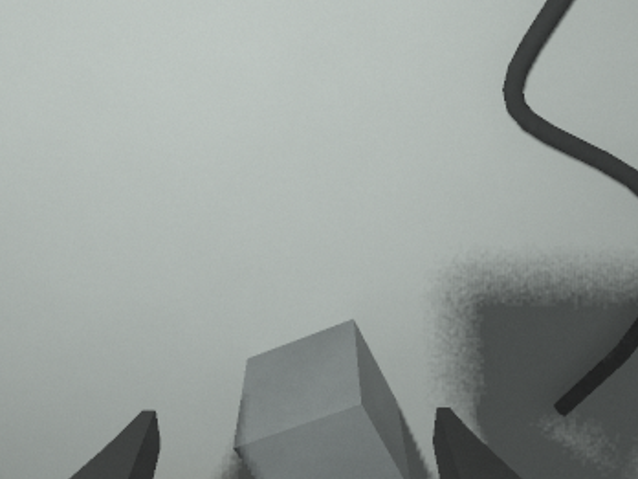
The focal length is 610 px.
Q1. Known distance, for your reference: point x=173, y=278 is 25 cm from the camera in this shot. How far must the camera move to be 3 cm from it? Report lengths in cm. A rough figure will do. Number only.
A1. 22

